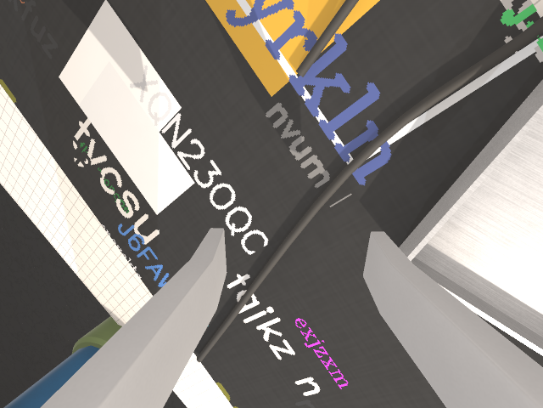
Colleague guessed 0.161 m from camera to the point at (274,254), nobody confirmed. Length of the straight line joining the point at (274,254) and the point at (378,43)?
~0.123 m
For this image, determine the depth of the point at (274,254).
~0.171 m
